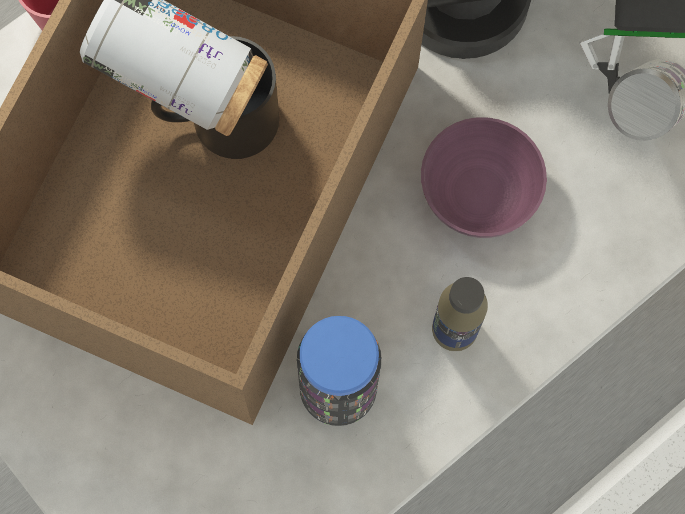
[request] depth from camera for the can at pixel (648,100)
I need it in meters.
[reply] 1.32 metres.
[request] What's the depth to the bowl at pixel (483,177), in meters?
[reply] 1.43 metres.
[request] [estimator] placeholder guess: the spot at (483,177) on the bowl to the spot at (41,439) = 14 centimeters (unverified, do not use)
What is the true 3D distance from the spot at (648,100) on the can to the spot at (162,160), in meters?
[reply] 0.47 metres.
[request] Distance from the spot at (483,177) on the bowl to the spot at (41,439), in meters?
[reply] 0.5 metres.
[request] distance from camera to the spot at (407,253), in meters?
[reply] 1.42 metres.
